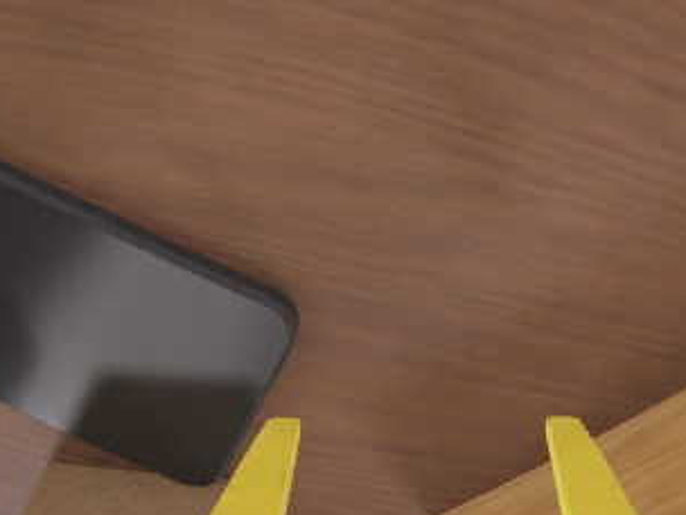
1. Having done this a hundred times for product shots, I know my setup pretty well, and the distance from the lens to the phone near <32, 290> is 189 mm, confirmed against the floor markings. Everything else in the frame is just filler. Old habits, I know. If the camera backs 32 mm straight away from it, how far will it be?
That comes to 221 mm.
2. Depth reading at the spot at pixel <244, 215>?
It's 184 mm away.
